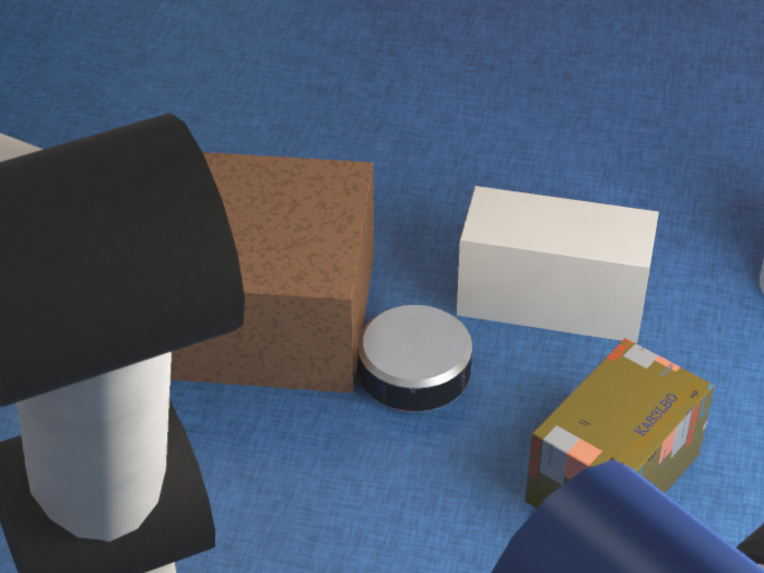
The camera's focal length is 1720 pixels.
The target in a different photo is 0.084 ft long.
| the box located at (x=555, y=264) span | 0.5 ft |
